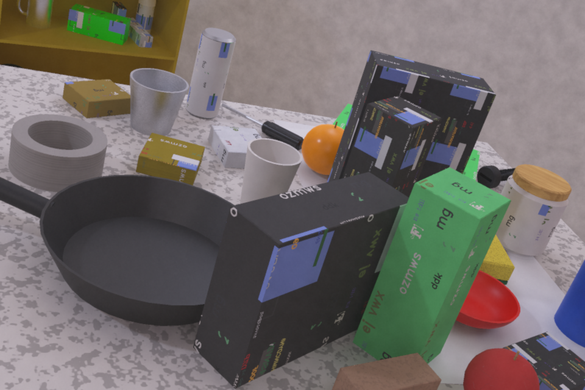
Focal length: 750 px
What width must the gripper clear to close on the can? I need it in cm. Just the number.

5.2

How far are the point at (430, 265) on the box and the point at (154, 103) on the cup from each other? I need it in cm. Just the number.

50.7

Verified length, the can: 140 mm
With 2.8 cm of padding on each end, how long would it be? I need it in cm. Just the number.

19.6

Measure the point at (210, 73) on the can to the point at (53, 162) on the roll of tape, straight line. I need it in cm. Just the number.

34.7

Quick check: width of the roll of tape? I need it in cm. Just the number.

10.7

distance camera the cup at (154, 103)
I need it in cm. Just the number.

104.3

